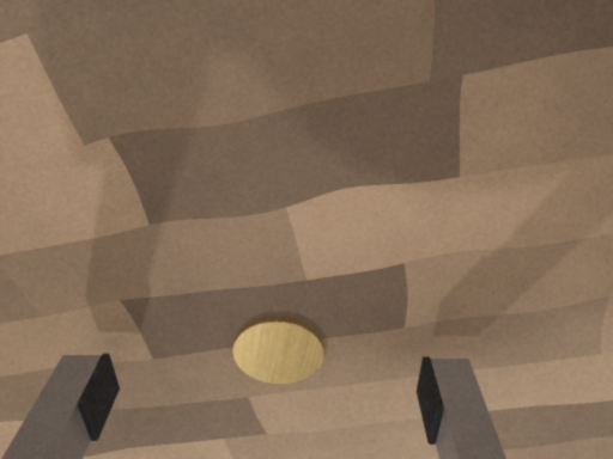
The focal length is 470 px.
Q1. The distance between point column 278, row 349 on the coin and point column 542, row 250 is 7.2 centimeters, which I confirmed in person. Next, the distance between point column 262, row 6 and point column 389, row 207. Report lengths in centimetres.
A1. 4.9 centimeters

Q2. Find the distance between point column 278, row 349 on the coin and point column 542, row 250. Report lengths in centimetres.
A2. 7.2 centimeters

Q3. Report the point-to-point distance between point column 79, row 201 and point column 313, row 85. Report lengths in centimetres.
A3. 5.9 centimeters

